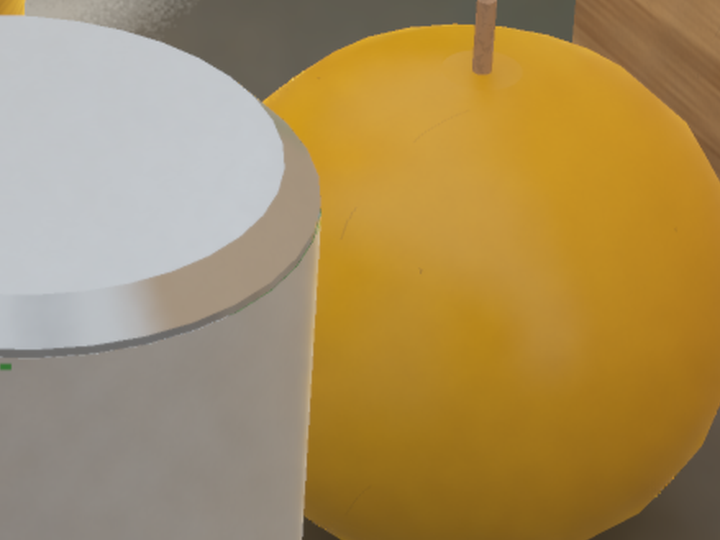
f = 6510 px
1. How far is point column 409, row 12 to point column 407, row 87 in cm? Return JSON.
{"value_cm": 15.2}
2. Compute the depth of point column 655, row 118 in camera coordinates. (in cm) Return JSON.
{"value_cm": 81.9}
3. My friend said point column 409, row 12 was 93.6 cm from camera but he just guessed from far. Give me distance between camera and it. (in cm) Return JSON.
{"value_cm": 96.4}
